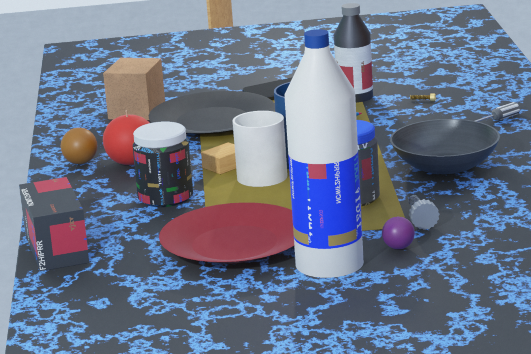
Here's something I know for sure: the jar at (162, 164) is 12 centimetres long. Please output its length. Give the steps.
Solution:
Real size = 12.0 cm (as stated)
There's nothing to calculate: the length is 12.0 cm.
